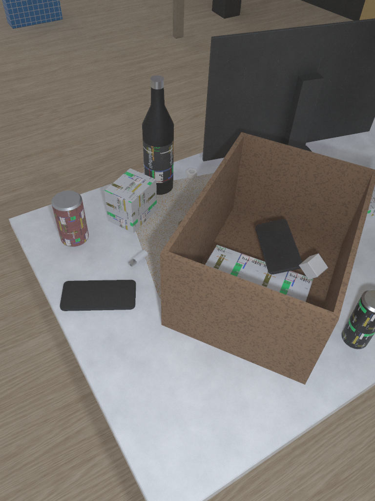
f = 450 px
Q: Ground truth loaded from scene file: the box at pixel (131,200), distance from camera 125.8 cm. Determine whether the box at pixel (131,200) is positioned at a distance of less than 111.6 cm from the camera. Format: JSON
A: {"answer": false}
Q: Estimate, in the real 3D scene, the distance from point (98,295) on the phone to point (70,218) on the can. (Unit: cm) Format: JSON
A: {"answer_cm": 22.3}
